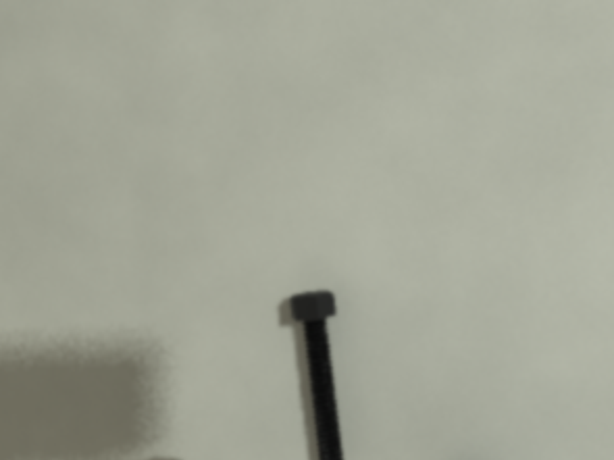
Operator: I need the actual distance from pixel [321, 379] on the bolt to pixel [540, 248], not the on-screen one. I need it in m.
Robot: 0.056 m
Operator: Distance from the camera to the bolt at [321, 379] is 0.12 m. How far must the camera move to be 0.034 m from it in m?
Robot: 0.086 m
